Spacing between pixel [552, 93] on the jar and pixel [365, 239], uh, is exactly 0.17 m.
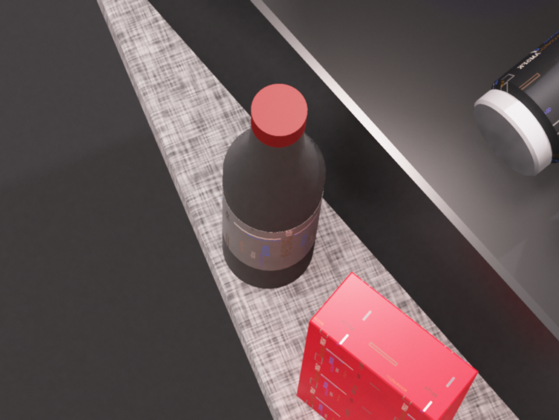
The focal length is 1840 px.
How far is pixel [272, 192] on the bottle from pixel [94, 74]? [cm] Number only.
115

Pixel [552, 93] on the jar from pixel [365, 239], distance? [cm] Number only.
17

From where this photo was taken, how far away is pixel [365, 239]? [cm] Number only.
133.5

